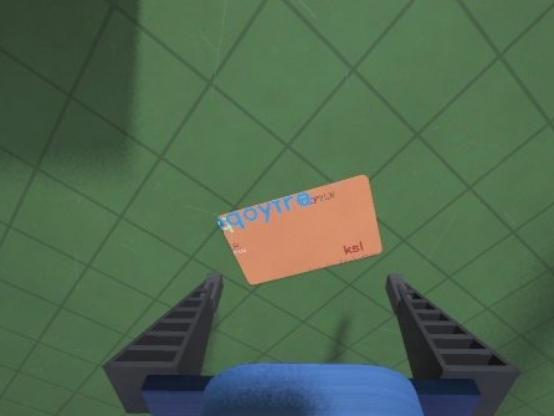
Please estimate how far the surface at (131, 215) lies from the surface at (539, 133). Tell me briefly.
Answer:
Approximately 22 cm.
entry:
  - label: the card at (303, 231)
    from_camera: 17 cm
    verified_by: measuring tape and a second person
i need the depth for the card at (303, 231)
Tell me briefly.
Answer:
17 cm from the camera.
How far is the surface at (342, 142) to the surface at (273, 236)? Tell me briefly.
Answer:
Straight line: 6 cm.
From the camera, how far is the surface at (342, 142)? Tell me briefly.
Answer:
The depth is 15 cm.
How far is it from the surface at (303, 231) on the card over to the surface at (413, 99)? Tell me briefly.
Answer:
Straight line: 8 cm.
